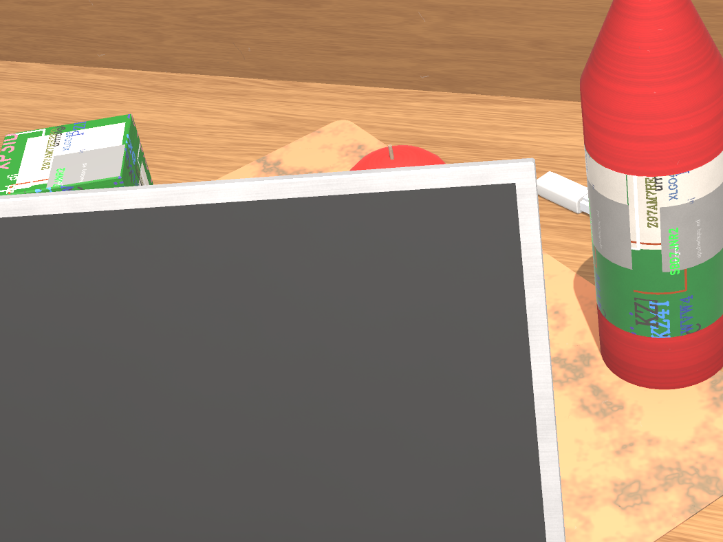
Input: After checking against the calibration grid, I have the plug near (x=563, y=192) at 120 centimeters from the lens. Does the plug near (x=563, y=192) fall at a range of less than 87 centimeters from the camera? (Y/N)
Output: N.
